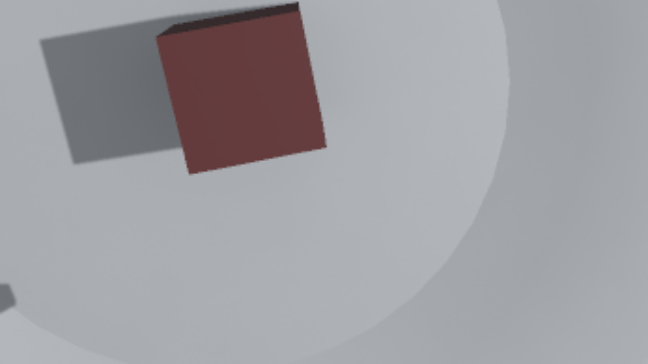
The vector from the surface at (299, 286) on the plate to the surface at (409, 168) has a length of 0.04 meters.
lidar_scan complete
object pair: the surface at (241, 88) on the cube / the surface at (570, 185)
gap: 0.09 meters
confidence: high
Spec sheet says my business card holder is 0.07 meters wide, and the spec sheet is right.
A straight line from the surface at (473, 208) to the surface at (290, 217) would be 0.05 meters long.
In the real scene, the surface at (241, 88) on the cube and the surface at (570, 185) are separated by 0.09 meters, point to point.
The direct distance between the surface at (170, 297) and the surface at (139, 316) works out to 0.01 meters.
